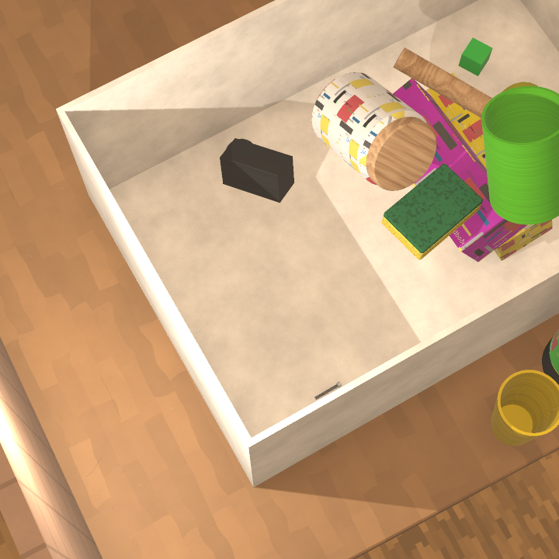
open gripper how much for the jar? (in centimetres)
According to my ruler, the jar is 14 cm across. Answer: 14 cm.
